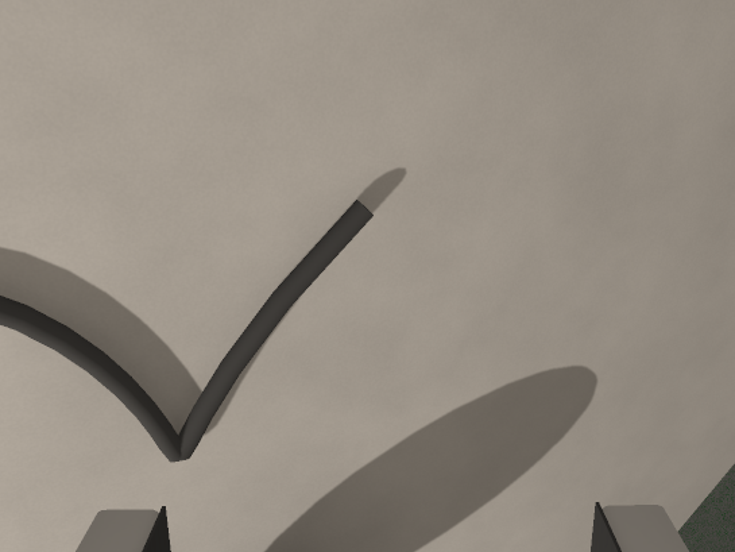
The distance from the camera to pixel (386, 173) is 199 mm.
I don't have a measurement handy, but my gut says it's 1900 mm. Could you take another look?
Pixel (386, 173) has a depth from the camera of 199 mm.
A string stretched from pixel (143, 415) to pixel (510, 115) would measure 128 mm.
